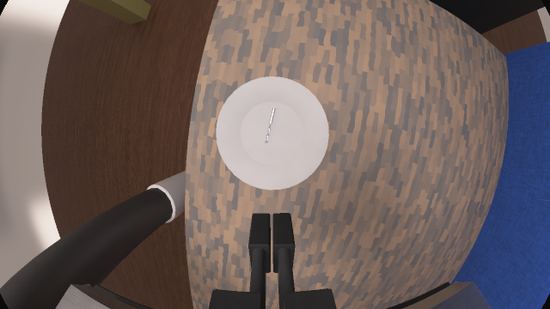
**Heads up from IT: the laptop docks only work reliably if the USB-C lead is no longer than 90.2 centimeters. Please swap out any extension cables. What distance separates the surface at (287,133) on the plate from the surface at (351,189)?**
14.8 centimeters

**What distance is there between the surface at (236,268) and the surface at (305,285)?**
16 centimeters

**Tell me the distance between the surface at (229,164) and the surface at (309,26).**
28.3 centimeters

